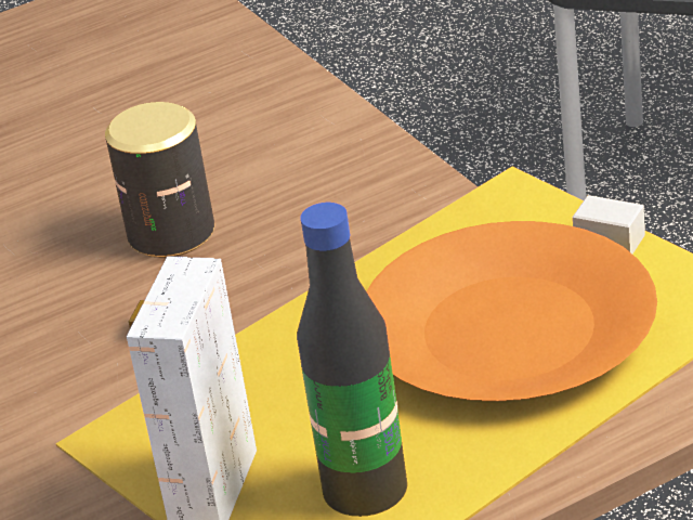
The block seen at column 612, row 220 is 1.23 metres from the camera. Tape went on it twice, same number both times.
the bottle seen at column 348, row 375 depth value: 1.03 metres
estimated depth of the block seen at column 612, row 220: 1.23 metres
